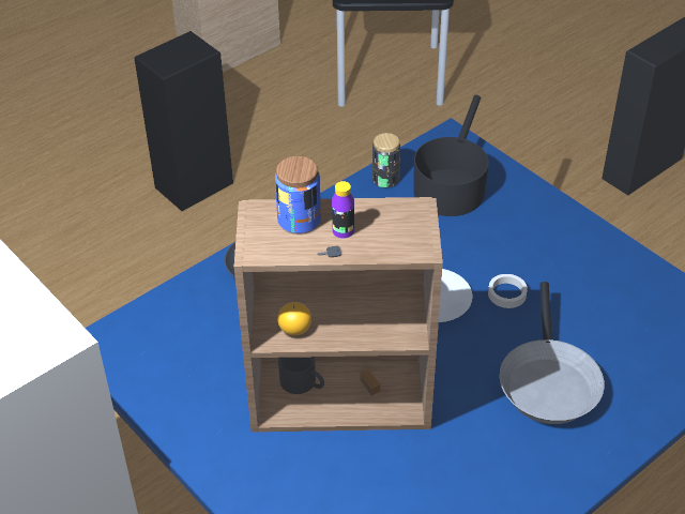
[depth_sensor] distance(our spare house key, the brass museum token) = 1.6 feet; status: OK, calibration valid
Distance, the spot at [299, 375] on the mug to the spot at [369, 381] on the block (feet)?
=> 0.5 feet
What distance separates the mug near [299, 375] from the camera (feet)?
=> 8.9 feet
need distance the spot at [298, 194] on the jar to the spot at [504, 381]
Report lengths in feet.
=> 2.5 feet
